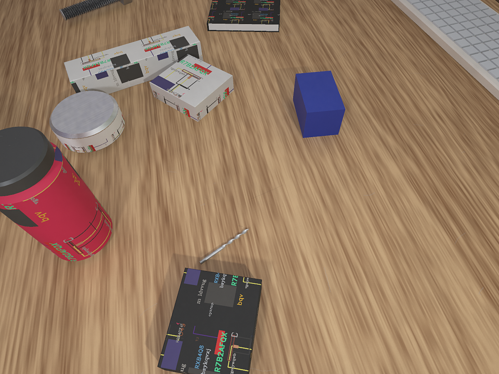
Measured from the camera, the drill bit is 0.35 metres away.
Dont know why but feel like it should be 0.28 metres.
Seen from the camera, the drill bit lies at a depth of 0.35 metres.
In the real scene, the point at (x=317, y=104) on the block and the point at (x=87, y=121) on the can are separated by 0.28 metres, point to point.
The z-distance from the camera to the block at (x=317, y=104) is 0.41 metres.
